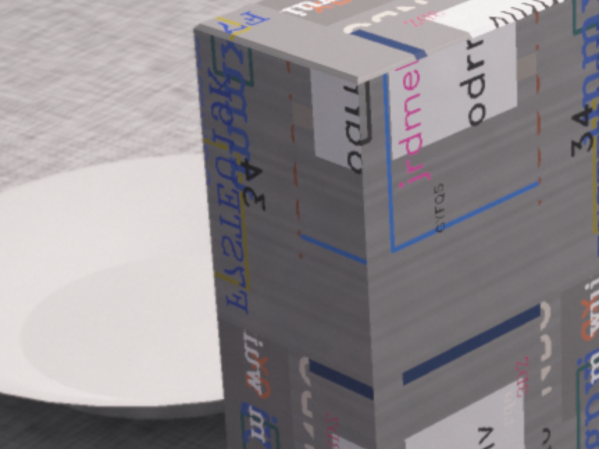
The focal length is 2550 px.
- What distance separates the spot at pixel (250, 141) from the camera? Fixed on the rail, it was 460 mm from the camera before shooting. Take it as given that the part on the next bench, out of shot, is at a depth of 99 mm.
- Using the given value, 460 mm.
